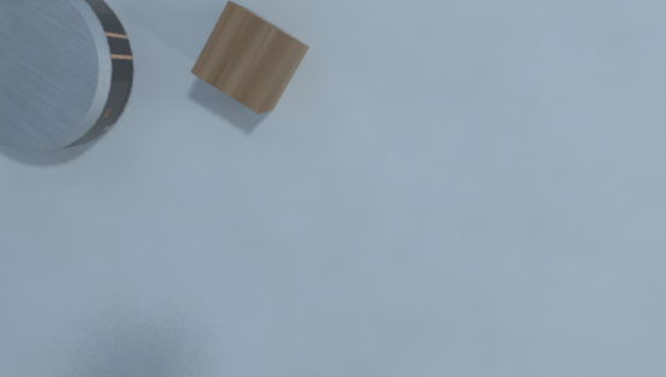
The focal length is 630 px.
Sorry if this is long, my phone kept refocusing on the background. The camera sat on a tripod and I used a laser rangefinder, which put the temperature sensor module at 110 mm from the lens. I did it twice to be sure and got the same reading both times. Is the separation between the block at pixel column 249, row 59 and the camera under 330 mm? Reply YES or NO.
YES

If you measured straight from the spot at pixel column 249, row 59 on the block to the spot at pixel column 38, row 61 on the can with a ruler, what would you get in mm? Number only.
102

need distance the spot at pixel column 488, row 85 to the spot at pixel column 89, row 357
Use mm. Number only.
264

